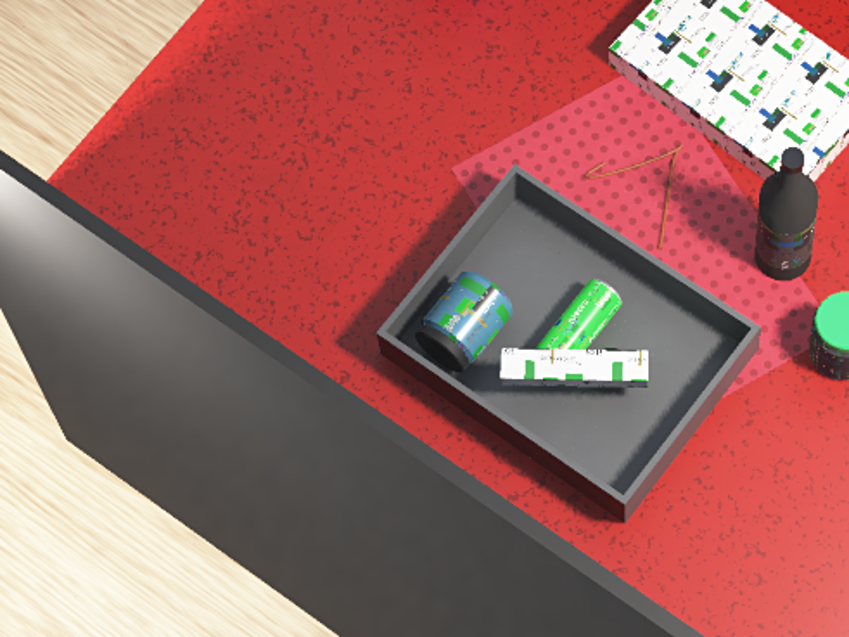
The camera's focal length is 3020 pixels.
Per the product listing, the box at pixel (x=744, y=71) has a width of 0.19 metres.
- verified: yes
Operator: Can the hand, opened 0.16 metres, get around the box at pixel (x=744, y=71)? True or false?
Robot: false
